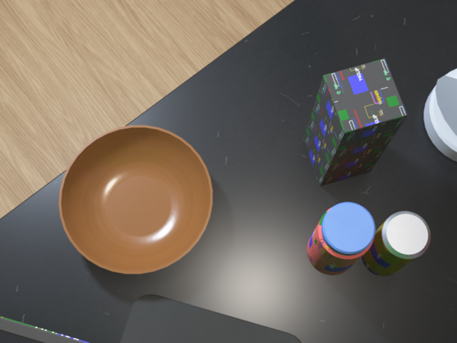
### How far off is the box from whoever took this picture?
~74.4 cm

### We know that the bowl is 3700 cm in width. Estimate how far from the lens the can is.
~77.8 cm

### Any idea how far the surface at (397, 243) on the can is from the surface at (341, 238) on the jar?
~6.3 cm

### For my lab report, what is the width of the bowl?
I think there's been a mix-up: it looks like 18.8 cm, not 3700 cm.

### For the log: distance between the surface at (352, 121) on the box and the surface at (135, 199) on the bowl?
~32 cm

